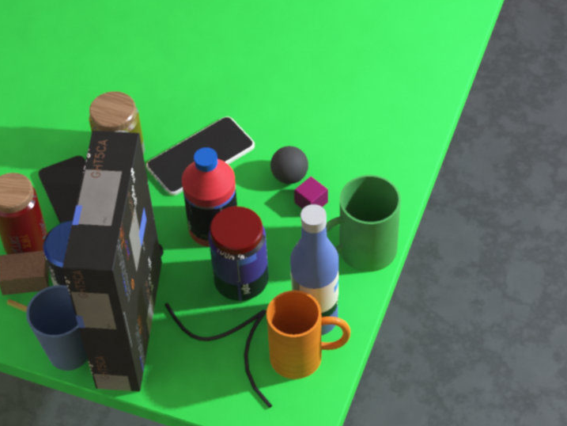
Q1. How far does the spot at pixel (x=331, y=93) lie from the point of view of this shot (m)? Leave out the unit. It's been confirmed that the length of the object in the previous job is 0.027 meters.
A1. 2.1

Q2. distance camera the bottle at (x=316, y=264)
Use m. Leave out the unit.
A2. 1.7

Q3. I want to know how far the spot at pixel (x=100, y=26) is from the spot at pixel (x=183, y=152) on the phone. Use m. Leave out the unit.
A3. 0.3

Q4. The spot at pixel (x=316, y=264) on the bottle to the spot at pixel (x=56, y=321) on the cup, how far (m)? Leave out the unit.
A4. 0.4

